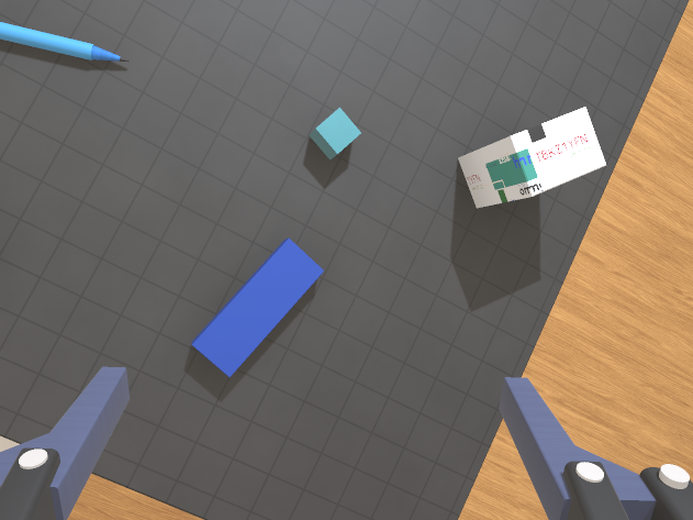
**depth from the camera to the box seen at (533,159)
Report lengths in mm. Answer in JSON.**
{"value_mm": 408}

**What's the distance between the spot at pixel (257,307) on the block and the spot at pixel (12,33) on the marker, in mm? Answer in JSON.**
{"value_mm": 251}

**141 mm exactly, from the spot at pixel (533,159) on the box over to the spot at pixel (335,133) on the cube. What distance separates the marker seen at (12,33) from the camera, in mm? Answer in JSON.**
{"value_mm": 392}

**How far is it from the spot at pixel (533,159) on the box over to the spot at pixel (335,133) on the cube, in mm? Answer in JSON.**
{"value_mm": 141}

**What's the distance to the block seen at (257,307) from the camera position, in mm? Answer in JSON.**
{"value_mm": 422}

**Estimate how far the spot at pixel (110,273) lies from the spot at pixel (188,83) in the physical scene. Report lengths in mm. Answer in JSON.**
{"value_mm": 151}

